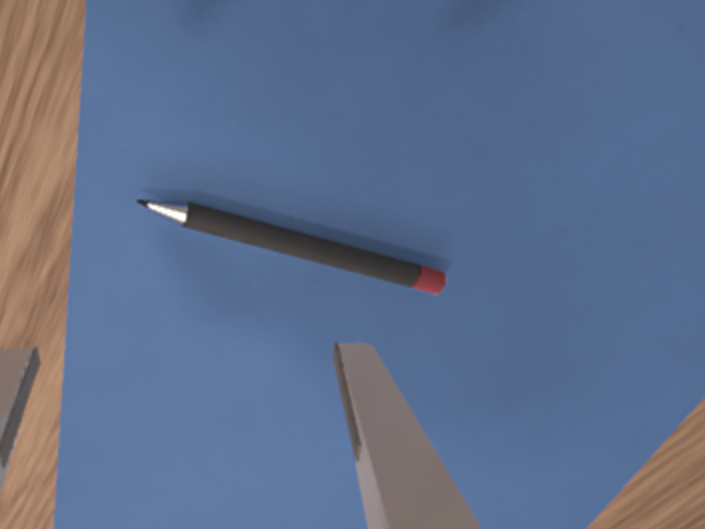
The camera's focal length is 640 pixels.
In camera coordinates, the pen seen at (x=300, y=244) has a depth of 9.6 inches.
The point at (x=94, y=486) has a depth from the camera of 12.5 inches.
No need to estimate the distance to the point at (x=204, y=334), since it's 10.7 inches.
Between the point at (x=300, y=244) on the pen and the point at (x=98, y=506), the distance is 8 inches.
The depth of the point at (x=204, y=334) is 10.7 inches.
